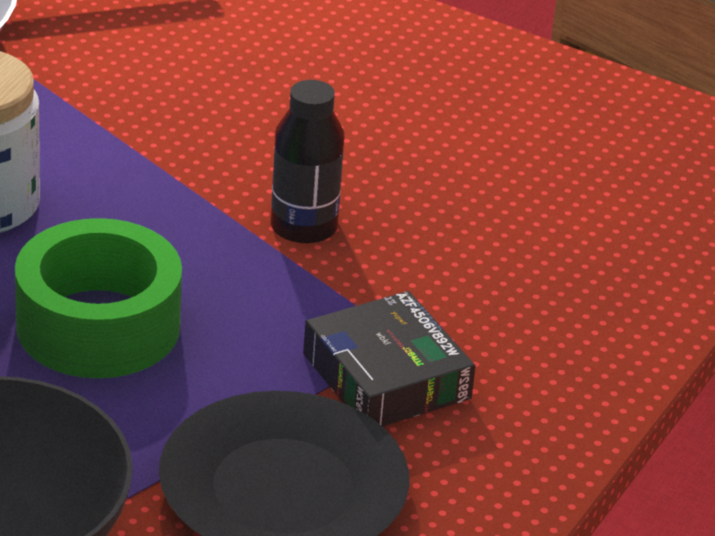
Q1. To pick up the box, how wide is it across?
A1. 0.09 metres.

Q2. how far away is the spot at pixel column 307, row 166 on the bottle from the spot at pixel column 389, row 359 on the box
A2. 0.17 metres.

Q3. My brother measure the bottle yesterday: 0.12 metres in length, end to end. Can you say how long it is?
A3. 0.12 metres.

